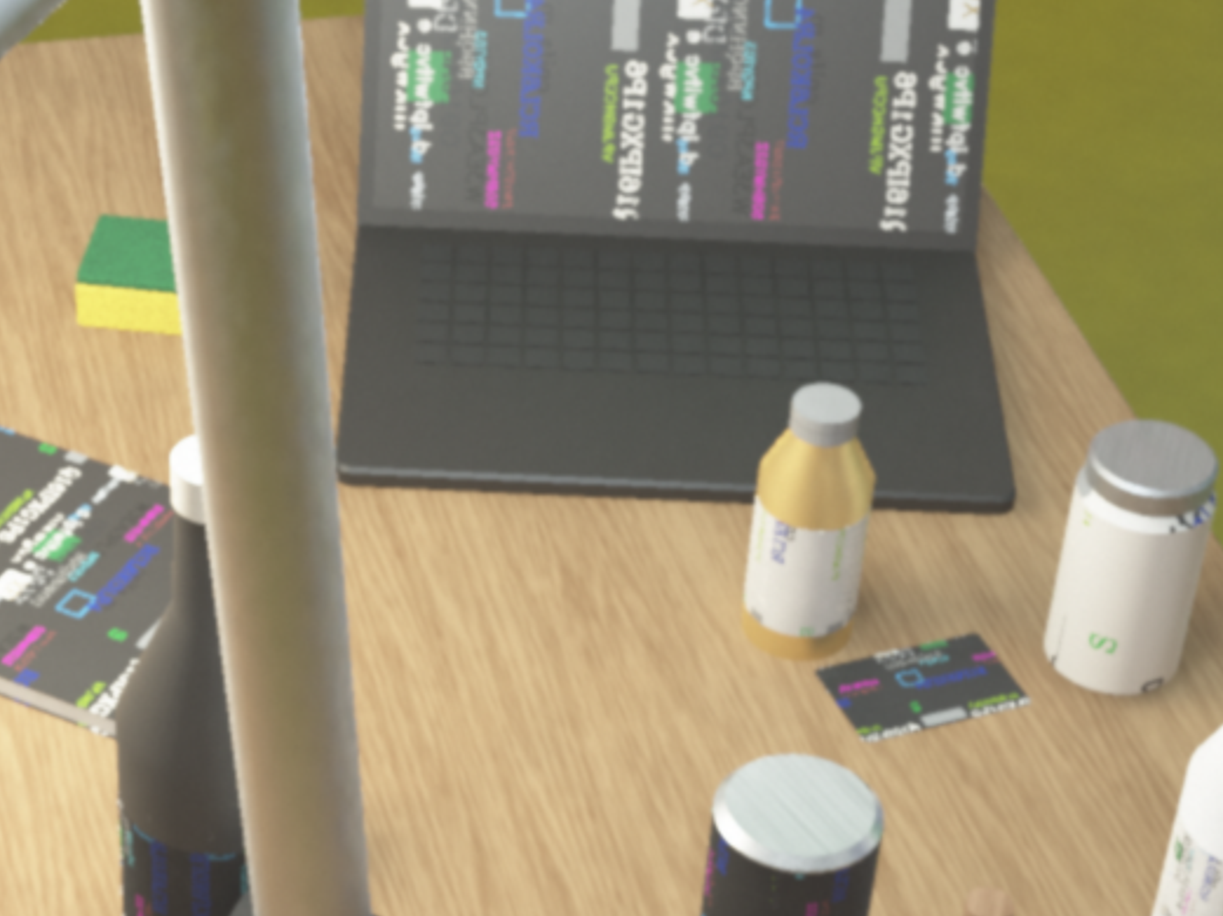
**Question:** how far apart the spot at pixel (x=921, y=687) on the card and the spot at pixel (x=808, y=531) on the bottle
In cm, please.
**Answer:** Around 10 cm.

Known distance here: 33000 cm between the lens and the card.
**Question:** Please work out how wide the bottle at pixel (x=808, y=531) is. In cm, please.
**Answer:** Around 5 cm.

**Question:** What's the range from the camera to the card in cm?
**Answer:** Roughly 150 cm. The 33000 cm figure must have the wrong number or unit.

